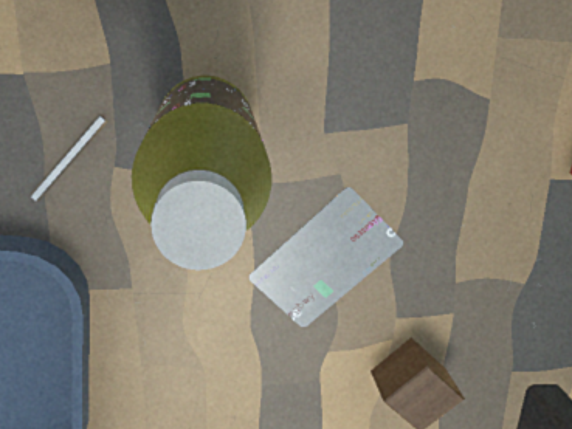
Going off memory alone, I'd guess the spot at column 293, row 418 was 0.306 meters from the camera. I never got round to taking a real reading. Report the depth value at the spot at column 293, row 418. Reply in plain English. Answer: Approximately 0.427 meters.
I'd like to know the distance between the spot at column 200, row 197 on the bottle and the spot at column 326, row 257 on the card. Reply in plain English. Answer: ~0.211 meters
